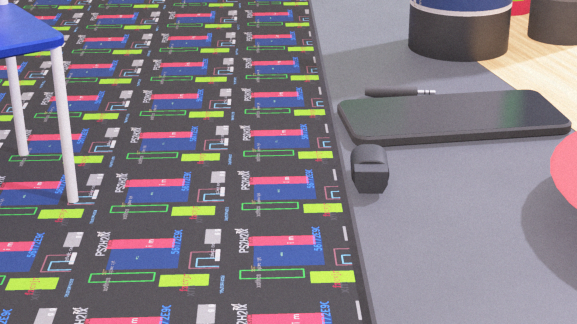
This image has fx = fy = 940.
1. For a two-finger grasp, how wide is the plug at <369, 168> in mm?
23
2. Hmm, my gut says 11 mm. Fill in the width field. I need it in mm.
23
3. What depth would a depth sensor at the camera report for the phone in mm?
663
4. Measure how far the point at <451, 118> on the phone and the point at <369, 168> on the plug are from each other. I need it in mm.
121
